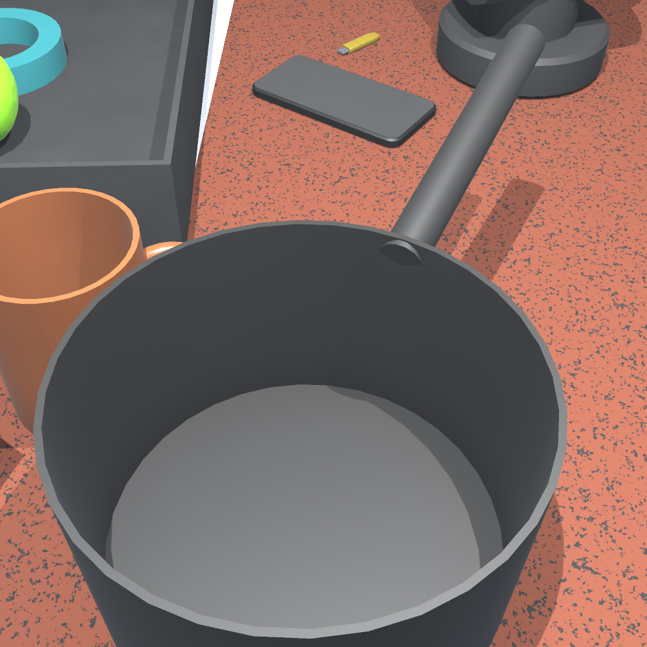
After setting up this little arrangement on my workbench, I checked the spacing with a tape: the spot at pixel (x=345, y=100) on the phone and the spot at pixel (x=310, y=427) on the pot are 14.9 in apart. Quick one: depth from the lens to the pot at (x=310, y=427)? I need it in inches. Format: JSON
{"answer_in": 20.8}
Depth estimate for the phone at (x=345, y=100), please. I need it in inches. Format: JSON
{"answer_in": 31.1}
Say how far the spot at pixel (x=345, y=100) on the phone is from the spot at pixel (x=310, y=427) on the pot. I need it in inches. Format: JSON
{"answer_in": 14.9}
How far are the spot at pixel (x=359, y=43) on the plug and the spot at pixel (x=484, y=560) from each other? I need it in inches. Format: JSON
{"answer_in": 23.1}
